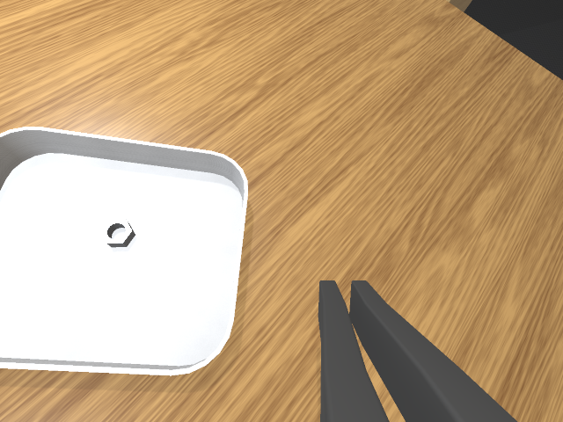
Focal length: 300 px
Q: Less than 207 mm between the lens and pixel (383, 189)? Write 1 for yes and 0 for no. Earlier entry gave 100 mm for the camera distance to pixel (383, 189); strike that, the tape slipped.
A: 0
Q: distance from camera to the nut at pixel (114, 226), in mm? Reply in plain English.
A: 231 mm, roughly.
